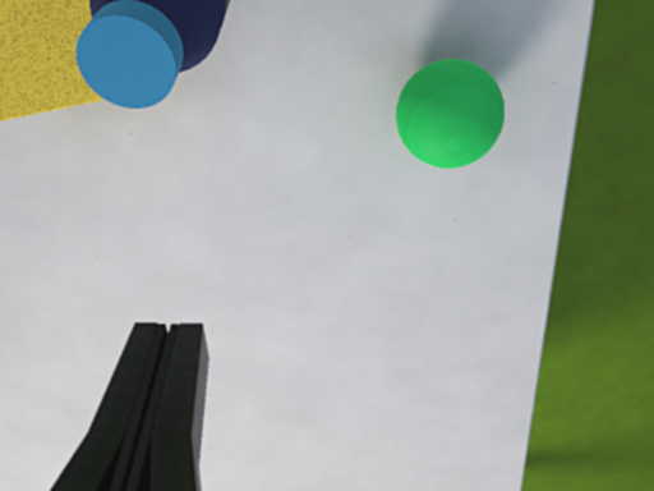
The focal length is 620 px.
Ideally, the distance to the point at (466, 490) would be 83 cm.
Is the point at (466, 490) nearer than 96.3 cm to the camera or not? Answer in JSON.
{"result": true}
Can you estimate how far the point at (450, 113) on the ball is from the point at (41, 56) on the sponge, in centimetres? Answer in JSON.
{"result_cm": 20.1}
